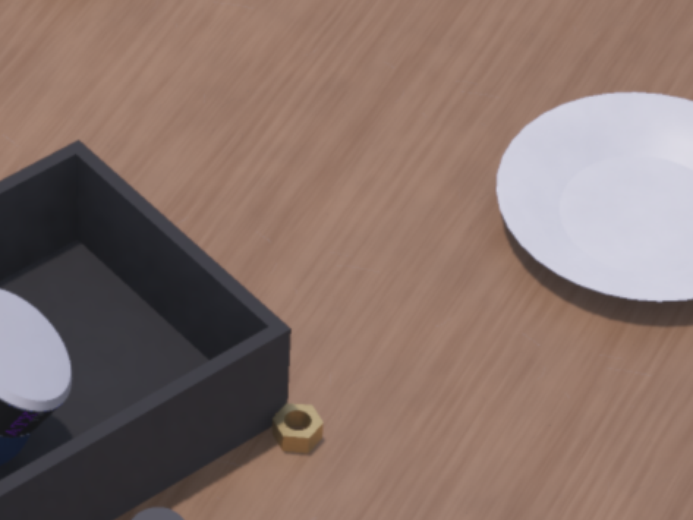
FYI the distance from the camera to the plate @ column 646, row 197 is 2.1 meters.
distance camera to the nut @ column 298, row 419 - 1.96 meters
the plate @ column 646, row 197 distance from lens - 2.1 meters
